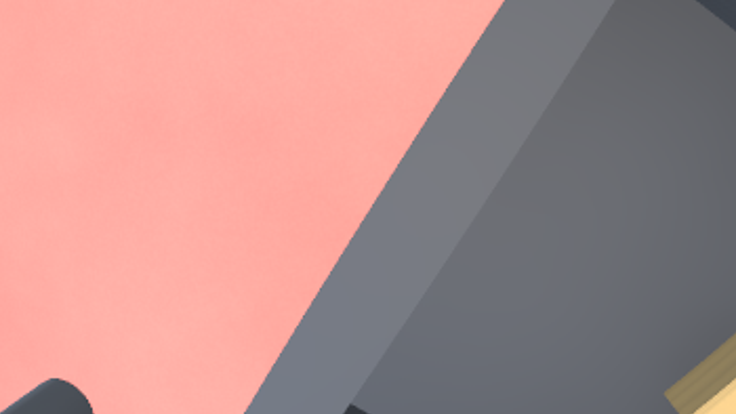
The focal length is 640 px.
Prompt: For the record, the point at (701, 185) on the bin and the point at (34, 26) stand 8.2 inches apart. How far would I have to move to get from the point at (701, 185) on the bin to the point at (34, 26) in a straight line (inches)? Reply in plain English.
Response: Straight line: 8.2 inches.

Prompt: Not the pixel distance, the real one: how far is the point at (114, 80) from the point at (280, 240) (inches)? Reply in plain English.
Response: I get 2.8 inches.

